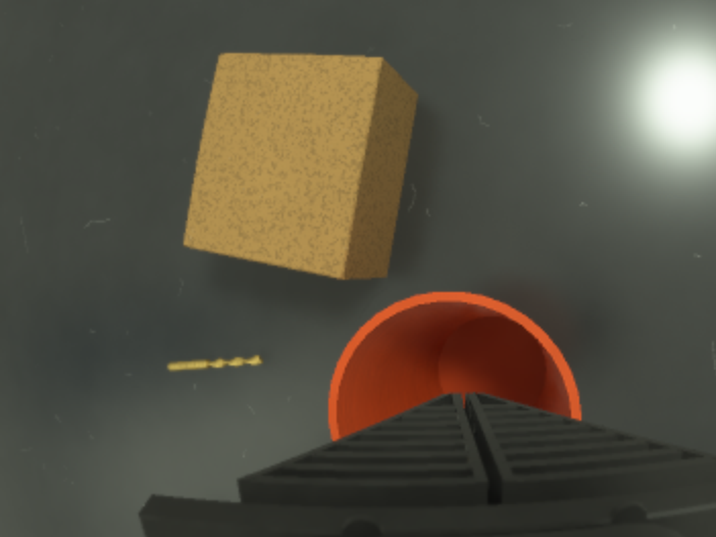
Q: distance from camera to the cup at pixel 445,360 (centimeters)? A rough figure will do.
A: The depth is 27 cm.
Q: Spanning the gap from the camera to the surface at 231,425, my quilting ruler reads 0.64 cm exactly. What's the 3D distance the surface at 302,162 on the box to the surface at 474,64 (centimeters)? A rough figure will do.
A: roughly 10 cm
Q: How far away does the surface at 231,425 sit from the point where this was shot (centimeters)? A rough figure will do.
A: That 0.64 cm doesn't fit this picture. I'd estimate 32 cm.
